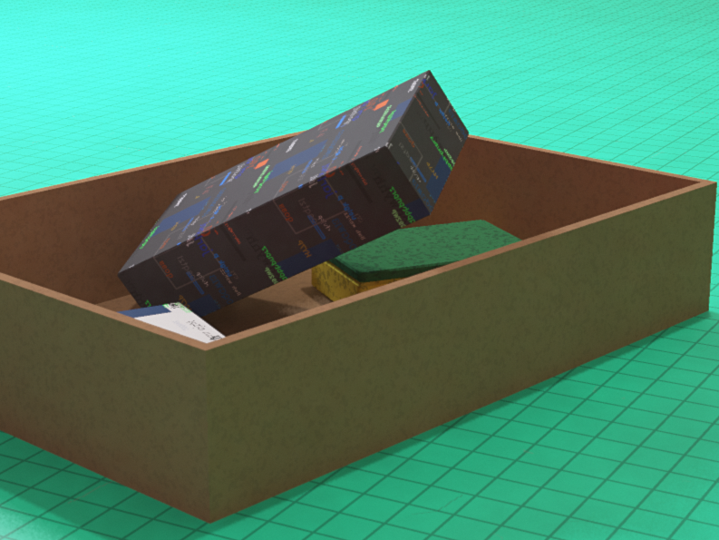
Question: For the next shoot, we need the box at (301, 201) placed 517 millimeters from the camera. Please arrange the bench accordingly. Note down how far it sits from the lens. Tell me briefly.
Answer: Roughly 832 millimeters from the viewpoint.

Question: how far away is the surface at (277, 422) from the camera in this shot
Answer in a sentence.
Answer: Its depth is about 703 millimeters.

